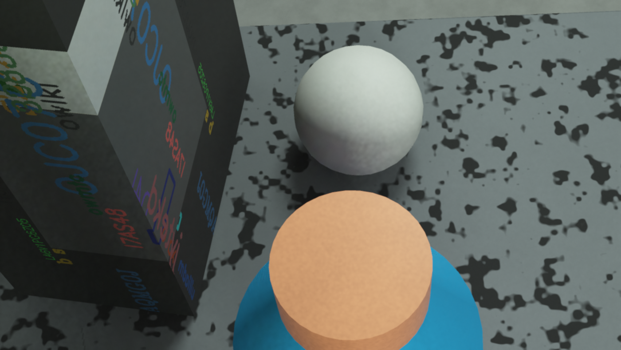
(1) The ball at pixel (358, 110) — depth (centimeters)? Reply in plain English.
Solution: 29.7 cm from the camera.
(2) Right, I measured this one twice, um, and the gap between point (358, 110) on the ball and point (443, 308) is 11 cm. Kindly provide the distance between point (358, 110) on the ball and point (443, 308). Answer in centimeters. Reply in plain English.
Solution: Straight line: 11 cm.
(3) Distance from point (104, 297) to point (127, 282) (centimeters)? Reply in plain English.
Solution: It comes to 1.8 cm.
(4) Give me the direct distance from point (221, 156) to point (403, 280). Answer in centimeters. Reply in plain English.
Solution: Straight line: 15.3 cm.
